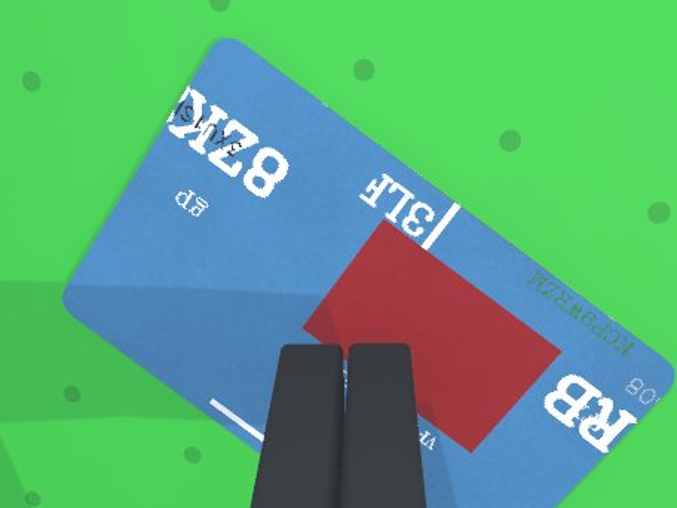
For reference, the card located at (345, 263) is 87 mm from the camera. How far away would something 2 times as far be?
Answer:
174 mm
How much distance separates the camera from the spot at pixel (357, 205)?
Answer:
85 mm
